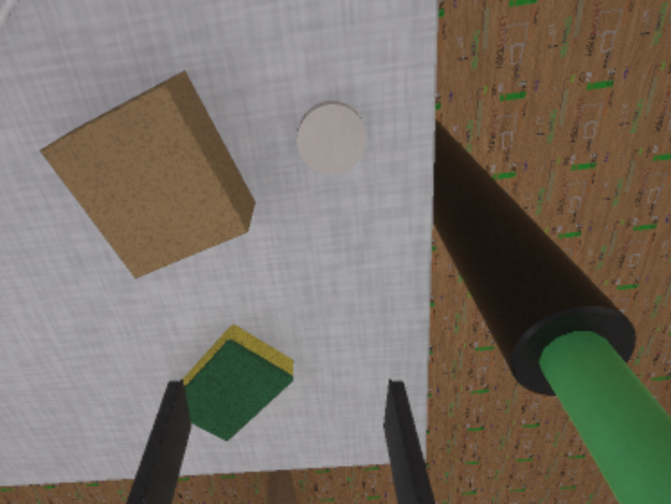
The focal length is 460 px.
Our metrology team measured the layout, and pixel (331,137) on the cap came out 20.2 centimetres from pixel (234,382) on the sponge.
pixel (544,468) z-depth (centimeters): 177.9
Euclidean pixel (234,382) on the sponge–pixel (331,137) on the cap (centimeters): 20.2
